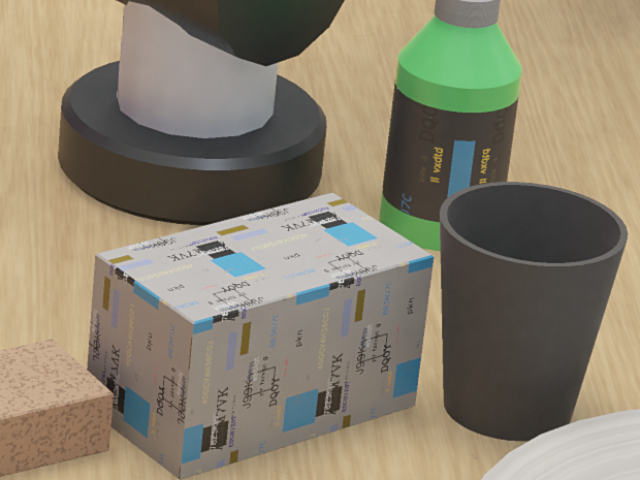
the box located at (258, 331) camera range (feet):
4
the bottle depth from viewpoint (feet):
5
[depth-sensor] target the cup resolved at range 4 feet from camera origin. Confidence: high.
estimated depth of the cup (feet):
4
